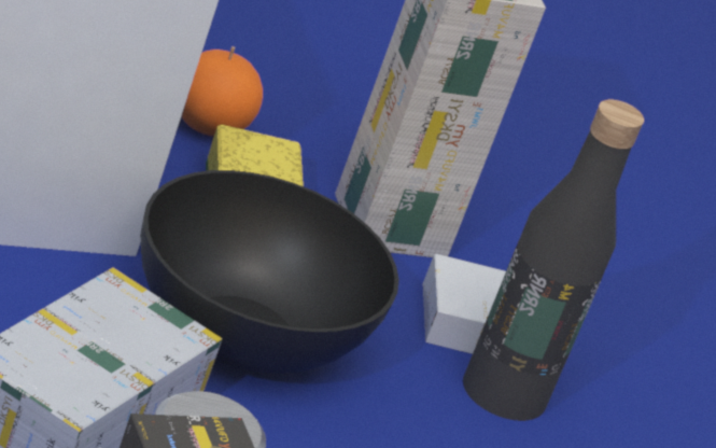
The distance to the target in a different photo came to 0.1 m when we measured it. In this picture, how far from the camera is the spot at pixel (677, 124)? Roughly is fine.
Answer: 2.5 m
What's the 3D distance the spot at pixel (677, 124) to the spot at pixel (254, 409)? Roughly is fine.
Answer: 0.6 m
